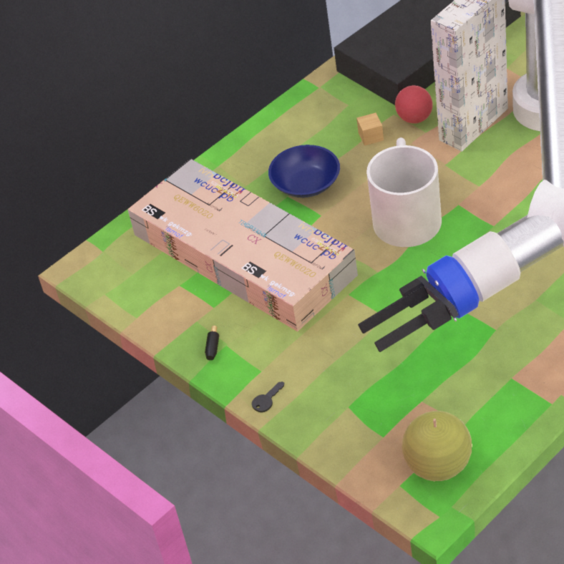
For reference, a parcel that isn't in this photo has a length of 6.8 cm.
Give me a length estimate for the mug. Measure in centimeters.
12 cm.
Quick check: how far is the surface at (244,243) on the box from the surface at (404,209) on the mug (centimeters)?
17 cm.
